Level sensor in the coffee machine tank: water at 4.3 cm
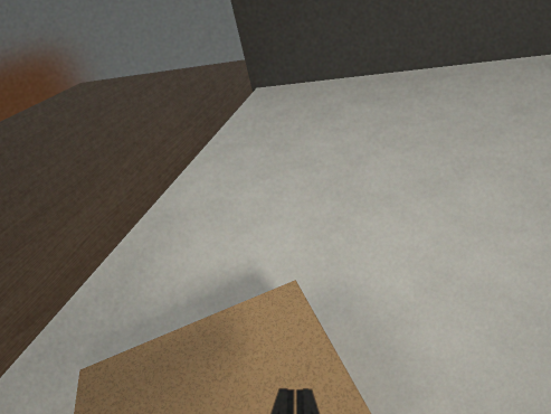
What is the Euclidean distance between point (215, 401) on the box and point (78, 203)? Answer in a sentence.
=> Between point (215, 401) on the box and point (78, 203), the distance is 234.2 cm.
